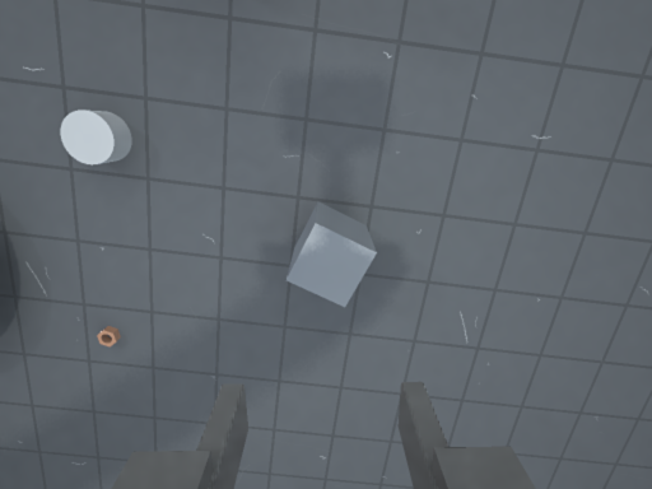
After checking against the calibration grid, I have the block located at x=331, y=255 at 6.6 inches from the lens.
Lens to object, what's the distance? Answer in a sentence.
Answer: The depth is 6.6 inches.
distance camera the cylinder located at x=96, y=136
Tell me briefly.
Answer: Depth: 7.1 inches.
